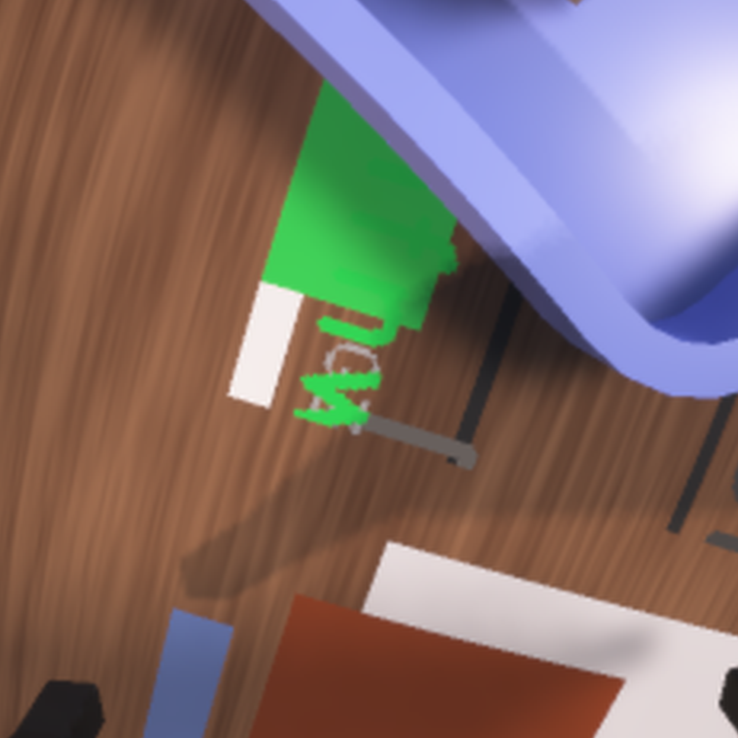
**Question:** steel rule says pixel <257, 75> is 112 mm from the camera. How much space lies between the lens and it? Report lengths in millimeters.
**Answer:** 112 mm

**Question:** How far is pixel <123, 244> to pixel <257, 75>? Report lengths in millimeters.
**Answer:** 34 mm

